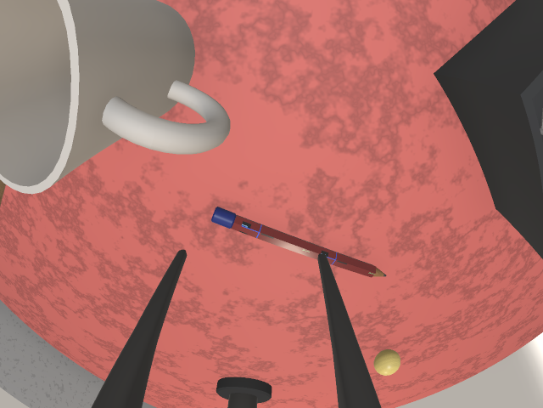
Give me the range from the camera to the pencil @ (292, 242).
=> 17.4 cm.
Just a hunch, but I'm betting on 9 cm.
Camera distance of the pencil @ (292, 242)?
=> 17.4 cm.
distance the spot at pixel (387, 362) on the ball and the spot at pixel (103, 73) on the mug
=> 35.1 cm.
